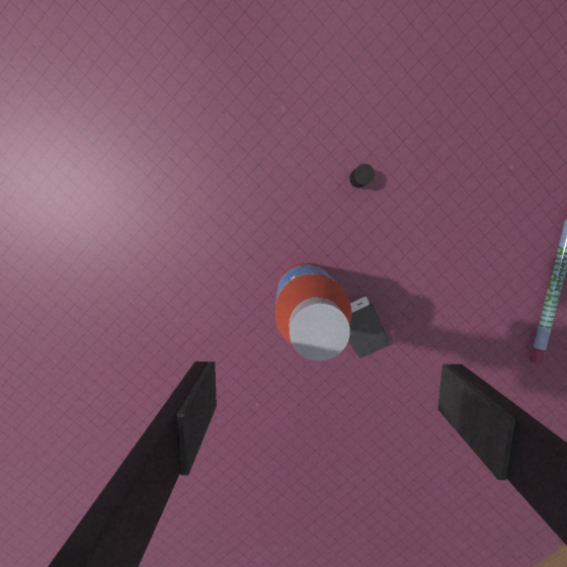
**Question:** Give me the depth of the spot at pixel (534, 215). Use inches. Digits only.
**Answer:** 9.3

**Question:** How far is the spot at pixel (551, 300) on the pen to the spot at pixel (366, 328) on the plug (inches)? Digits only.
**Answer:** 6.1

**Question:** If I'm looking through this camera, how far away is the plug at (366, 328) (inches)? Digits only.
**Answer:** 9.7

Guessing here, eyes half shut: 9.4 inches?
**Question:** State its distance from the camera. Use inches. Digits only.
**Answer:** 9.7

